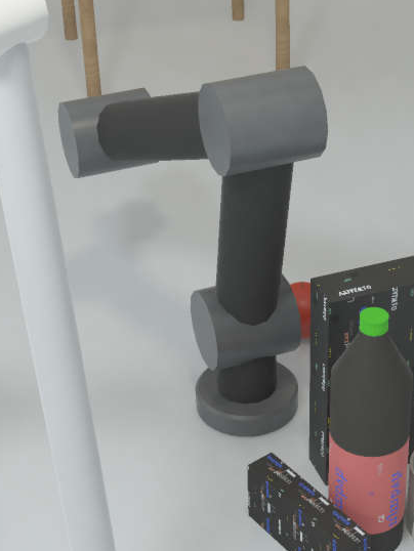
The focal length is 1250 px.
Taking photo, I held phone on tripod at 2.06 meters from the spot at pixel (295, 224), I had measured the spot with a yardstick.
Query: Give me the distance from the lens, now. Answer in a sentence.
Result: That's given as 2.06 meters.
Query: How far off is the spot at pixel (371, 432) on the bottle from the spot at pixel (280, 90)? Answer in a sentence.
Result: It comes to 0.38 meters.
